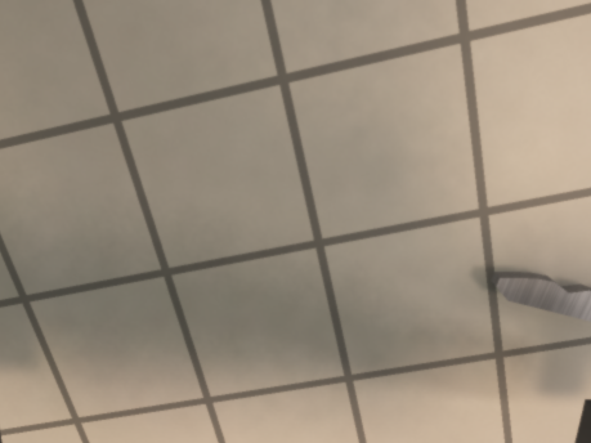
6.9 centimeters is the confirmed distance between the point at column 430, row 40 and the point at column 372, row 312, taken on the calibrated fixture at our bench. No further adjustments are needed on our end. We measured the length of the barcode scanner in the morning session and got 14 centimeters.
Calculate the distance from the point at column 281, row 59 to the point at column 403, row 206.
Straight line: 4.6 centimeters.
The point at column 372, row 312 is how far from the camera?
Depth: 12.3 centimeters.
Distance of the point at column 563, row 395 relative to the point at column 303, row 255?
I get 8.3 centimeters.
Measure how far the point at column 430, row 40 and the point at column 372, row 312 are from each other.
It comes to 6.9 centimeters.
